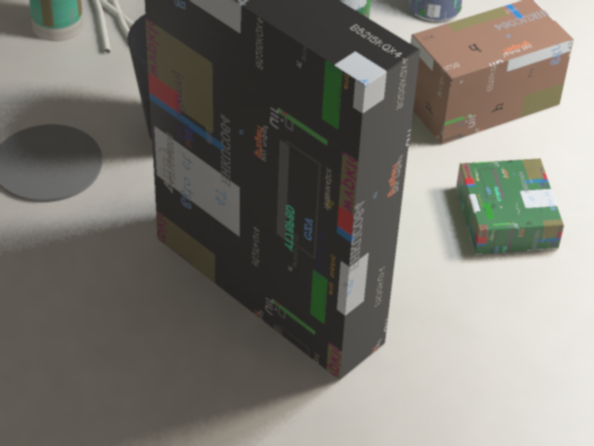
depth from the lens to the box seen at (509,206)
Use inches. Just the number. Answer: 46.9
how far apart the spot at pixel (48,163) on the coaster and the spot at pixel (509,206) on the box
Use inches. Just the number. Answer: 15.5
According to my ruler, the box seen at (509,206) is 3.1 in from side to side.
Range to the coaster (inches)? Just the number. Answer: 49.5
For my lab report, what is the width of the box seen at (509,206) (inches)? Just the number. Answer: 3.1
